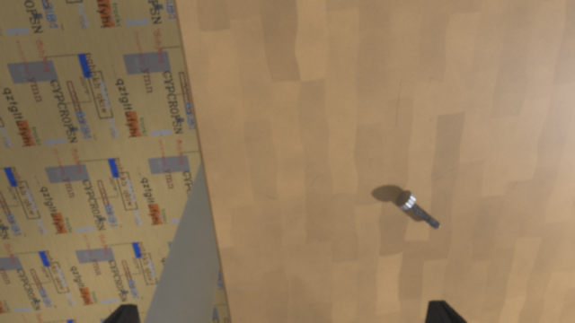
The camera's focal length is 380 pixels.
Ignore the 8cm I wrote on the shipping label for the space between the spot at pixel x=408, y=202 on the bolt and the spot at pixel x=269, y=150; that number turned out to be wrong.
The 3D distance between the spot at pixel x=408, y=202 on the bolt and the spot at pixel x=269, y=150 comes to 8.6cm.
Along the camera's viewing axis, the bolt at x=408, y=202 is 22.1cm out.
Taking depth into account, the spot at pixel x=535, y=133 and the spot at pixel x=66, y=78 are 97.6cm apart.
